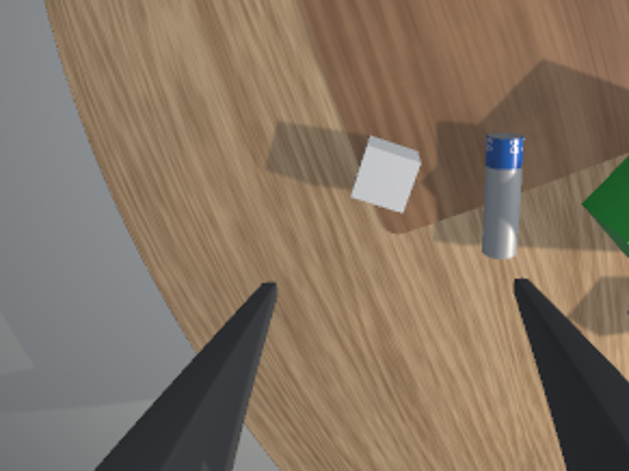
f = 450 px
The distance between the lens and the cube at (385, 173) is 0.224 meters.
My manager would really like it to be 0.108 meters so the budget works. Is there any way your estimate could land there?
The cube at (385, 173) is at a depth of 0.224 meters.
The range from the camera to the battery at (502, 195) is 0.227 meters.
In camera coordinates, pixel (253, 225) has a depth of 0.28 meters.
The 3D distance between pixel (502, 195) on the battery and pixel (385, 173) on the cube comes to 0.065 meters.
